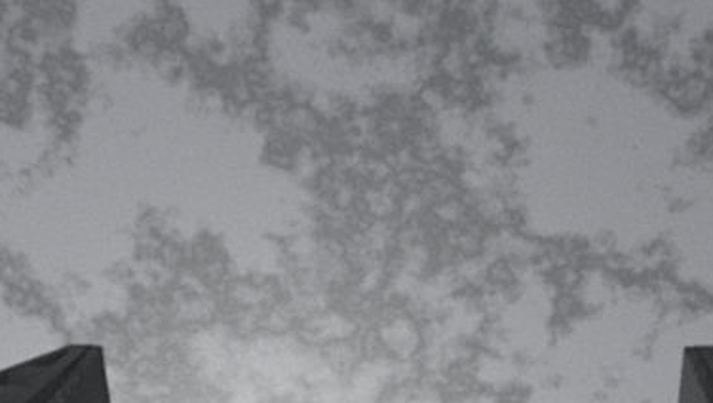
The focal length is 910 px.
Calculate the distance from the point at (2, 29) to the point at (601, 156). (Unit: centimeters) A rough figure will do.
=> 21
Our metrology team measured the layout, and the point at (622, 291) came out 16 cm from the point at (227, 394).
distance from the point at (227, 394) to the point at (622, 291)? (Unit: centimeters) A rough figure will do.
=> 16
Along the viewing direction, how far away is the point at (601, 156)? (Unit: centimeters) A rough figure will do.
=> 32
